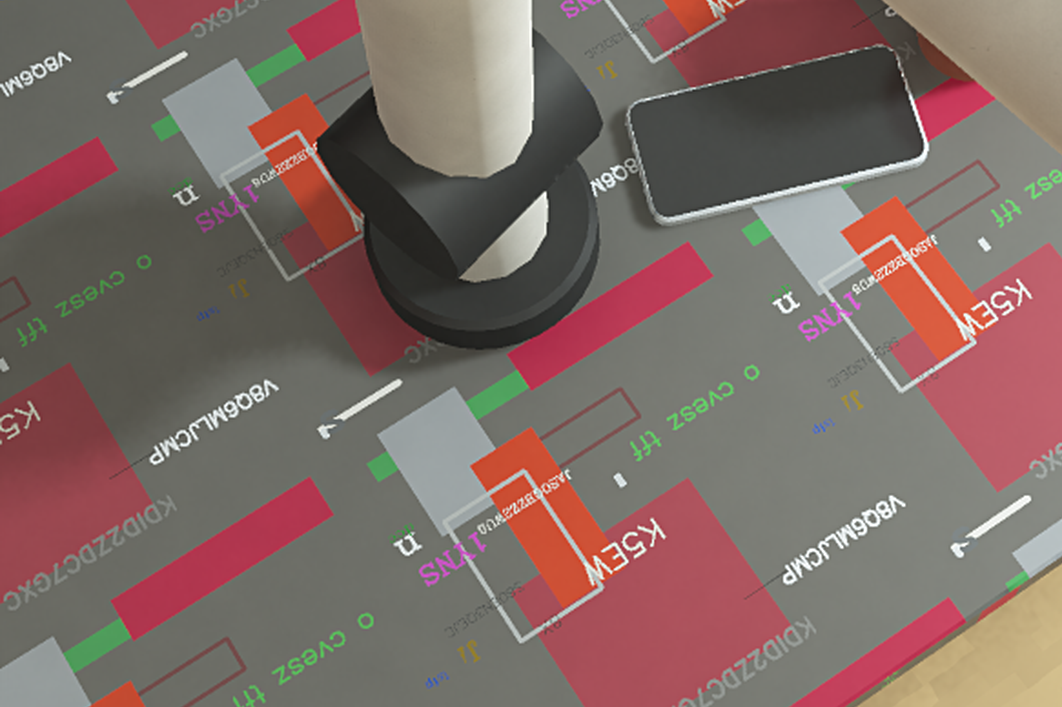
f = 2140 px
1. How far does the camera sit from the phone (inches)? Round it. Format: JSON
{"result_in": 45}
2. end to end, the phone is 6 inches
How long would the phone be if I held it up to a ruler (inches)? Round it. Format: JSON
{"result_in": 6}
